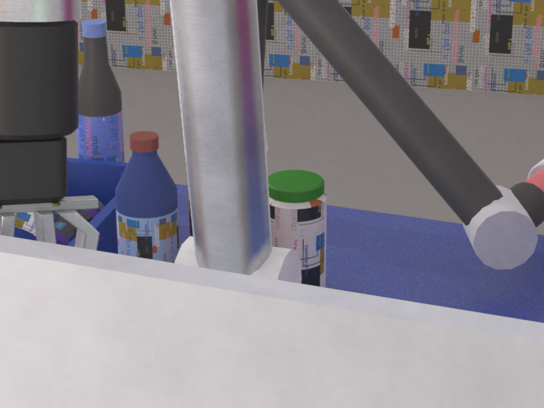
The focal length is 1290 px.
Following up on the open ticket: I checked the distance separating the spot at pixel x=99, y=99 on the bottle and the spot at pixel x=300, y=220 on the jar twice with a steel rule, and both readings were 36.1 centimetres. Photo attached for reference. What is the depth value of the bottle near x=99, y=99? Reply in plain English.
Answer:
That's 150 centimetres.
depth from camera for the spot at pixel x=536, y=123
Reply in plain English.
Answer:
The depth is 404.4 centimetres.
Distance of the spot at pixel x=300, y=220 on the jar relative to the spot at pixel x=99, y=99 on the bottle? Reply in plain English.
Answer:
It's 36.1 centimetres.
